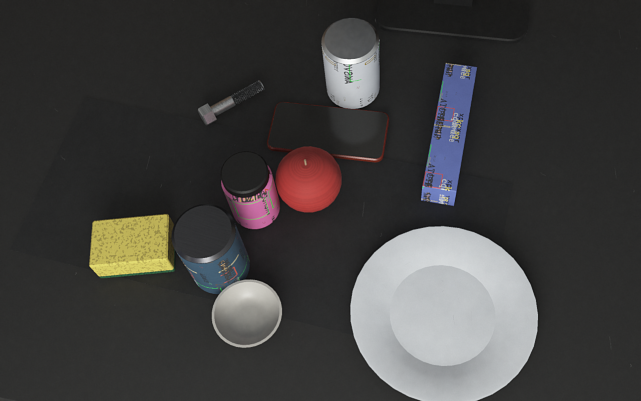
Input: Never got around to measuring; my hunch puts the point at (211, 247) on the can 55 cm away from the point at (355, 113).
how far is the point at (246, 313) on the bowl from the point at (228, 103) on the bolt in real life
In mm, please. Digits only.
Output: 301
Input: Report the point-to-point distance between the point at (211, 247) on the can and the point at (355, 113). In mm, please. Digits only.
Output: 306
